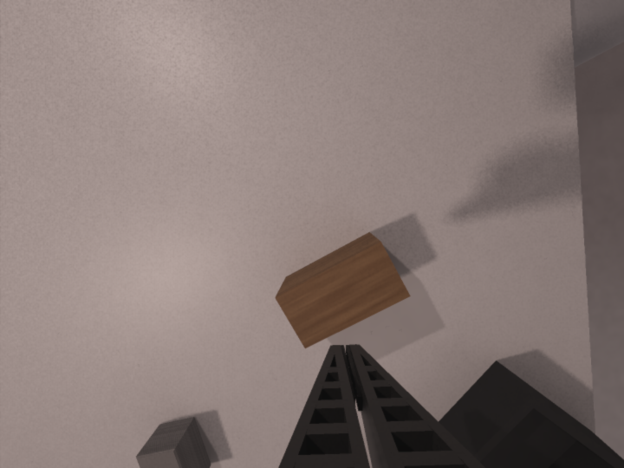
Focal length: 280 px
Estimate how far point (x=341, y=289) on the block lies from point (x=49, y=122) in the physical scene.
264 millimetres.

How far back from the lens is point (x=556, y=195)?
206 millimetres.

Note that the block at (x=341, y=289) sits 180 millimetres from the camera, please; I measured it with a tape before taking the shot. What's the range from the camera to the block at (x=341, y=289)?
180 millimetres.

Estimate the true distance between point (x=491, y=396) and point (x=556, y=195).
163 millimetres.

